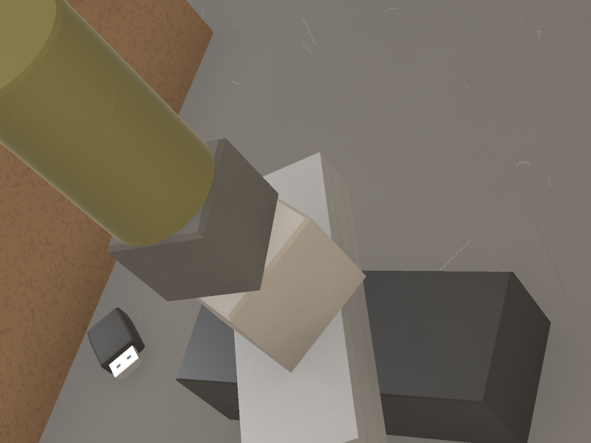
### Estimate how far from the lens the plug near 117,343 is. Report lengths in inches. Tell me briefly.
21.1 inches.

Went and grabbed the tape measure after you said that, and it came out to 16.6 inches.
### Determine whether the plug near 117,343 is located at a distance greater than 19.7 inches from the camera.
no

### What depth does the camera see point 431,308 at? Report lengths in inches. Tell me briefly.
13 inches.

